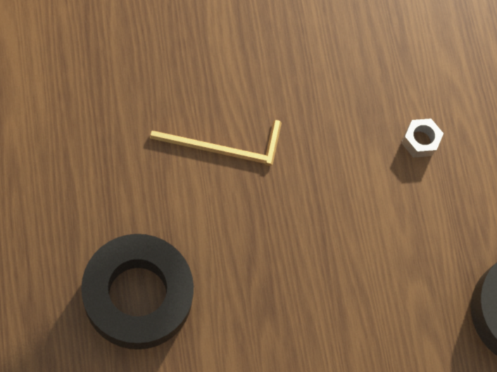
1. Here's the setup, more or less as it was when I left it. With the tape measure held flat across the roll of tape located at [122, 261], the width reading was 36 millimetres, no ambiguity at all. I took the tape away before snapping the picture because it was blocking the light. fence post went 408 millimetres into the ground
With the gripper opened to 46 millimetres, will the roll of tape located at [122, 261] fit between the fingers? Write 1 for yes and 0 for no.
1
